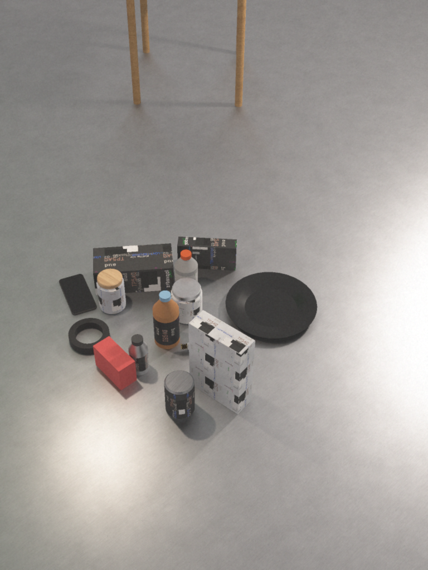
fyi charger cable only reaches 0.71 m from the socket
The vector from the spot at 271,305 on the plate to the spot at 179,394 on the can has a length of 0.47 m.
